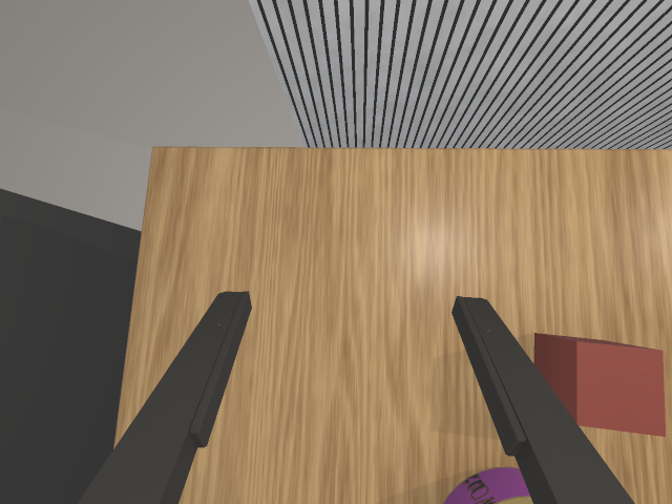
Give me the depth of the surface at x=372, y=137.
around 766 mm
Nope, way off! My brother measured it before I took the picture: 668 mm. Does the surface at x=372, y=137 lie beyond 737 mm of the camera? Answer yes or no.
no
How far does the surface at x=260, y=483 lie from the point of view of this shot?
around 164 mm
